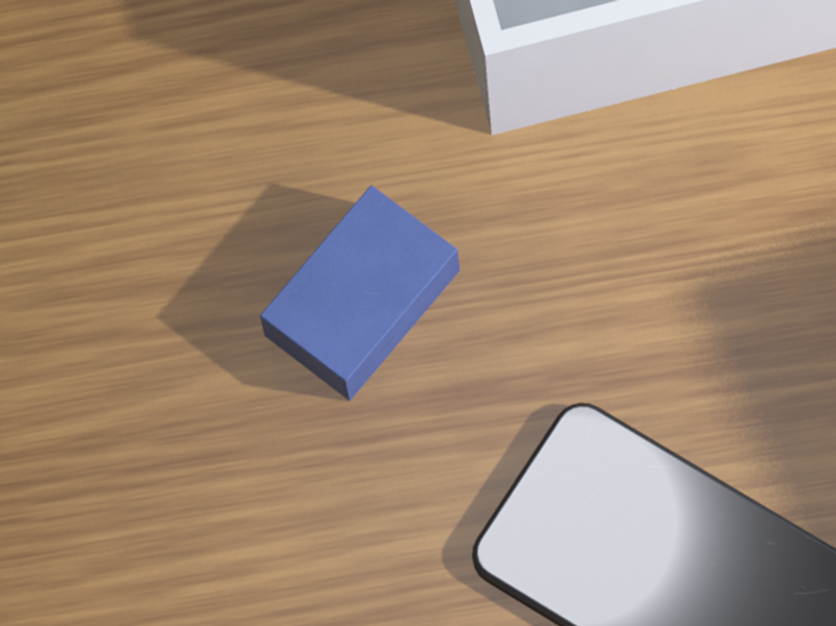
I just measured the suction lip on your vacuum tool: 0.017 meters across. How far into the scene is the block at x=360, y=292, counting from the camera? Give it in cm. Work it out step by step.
Physical span ≈ 4.1 cm
Edges: (313, 253), (407, 331)
Apparent span = √((407 - 313)² + (331 - 253)²) = 122 px
Focal length ≈ 4830 px
Depth = focal length · physical span / apparent span = 4830 · 4.1 / 122 = 162.3 cm
